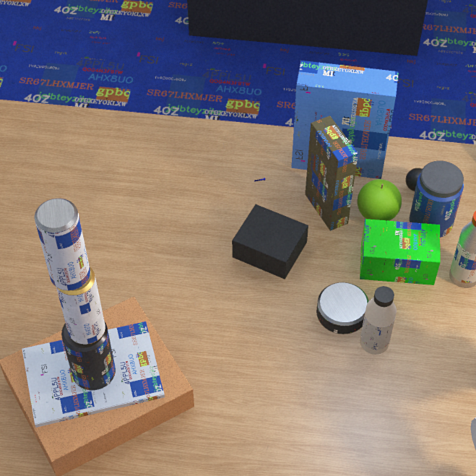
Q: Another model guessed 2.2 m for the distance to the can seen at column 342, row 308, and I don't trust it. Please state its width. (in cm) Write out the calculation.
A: Distance from the camera ~ 169.2 cm
Opposite edges: (317, 302), (364, 313)
Span in the image = sqrt((364 - 317)**2 + (313 - 302)**2) = 48 px
Focal length ~ 1040 px
True span = distance from the camera * span in the image / focal length = 169.2 * 48 / 1040 = 7.8 cm
